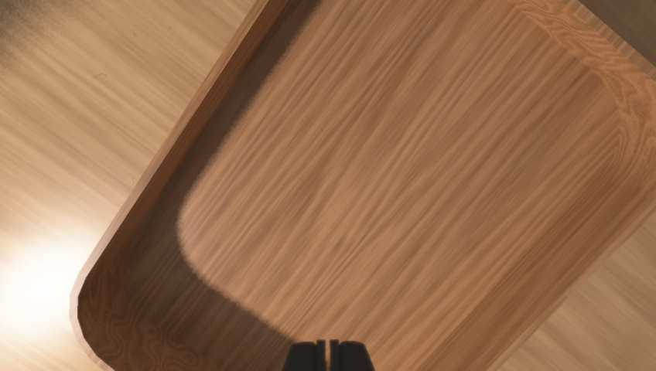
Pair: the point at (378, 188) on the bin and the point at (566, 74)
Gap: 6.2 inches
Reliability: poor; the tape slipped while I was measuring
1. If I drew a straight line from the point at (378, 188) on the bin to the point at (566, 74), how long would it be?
approx 5 inches
